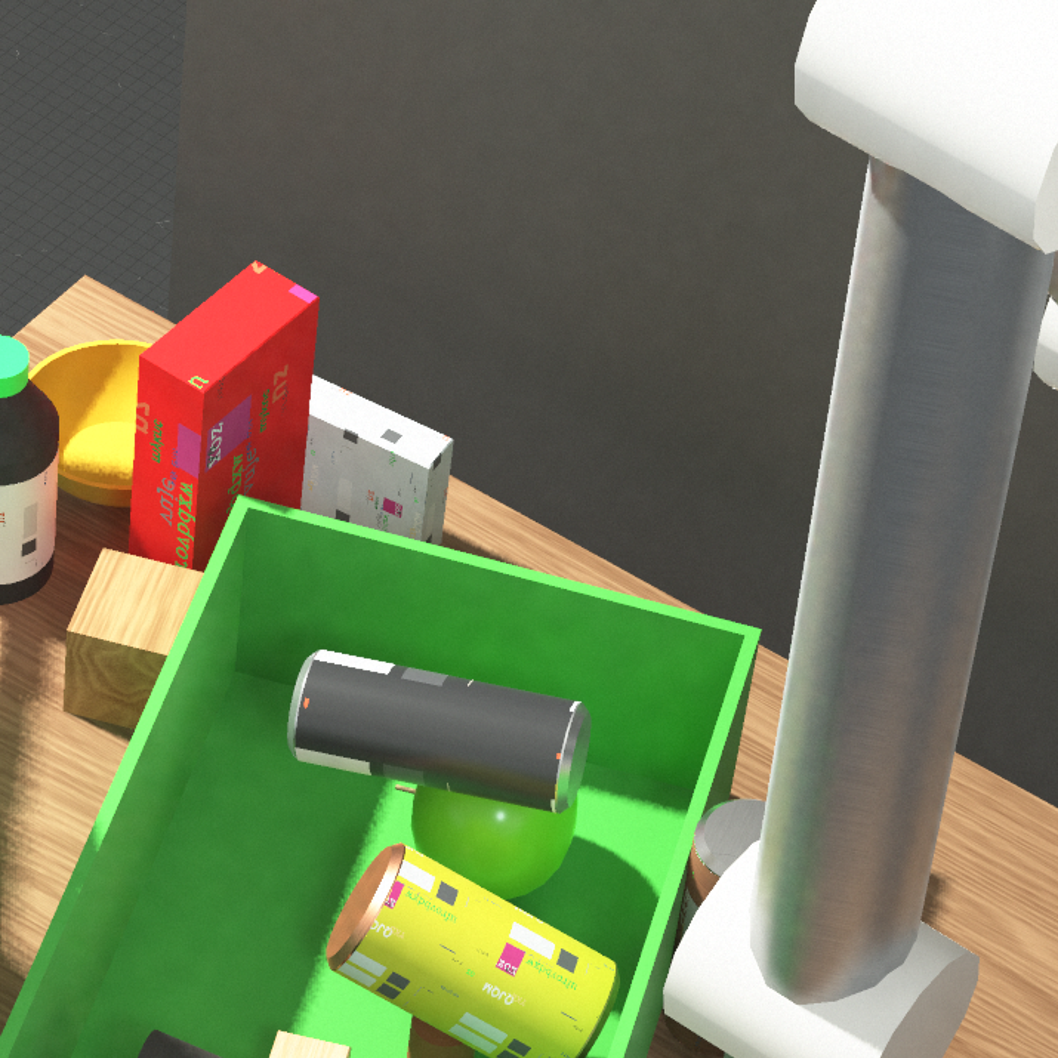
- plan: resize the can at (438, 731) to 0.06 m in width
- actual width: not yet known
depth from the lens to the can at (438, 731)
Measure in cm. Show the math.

Physical span ≈ 5.2 cm
Edge pixels: (427, 787), (449, 676)
Apparent span = √((449 − 427)² + (787 − 676)²) = 113 px
Focal length ≈ 5040 px
Depth = focal length × physical span / apparent span = 5040 × 5.2 / 113 = 231.9 cm
